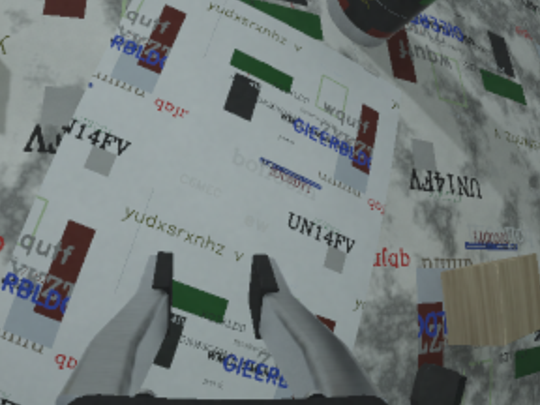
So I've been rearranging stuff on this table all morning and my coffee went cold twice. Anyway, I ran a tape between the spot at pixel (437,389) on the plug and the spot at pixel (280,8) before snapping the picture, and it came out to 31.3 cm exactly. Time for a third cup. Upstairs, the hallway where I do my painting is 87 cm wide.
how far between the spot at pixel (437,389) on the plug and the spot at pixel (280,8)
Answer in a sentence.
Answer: Between the spot at pixel (437,389) on the plug and the spot at pixel (280,8), the distance is 31.3 cm.
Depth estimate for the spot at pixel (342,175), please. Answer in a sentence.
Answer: The camera depth at the spot at pixel (342,175) is 33.8 cm.
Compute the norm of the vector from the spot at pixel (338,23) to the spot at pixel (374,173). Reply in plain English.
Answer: Straight-line distance, the spot at pixel (338,23) to the spot at pixel (374,173): 12.7 cm.
